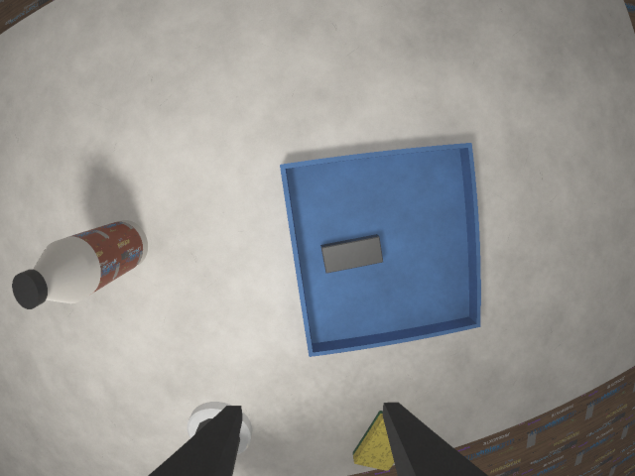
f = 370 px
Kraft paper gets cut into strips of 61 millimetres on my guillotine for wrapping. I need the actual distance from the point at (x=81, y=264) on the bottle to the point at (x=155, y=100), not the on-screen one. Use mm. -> 214
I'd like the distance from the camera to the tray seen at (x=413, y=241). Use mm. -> 421
